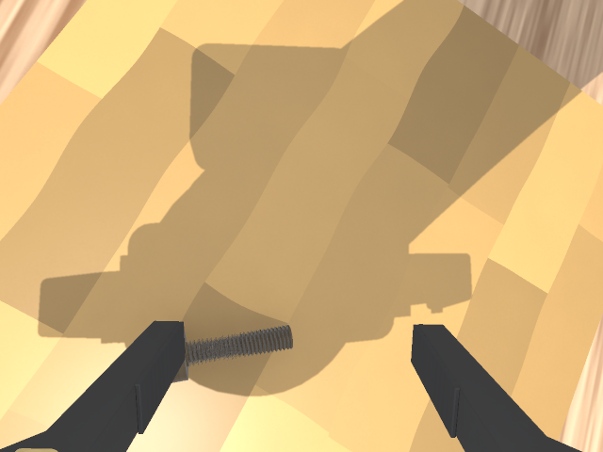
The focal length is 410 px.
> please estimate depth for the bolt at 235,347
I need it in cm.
roughly 12.5 centimeters
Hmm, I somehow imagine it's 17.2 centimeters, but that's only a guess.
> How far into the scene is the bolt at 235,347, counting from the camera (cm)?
roughly 12.5 centimeters
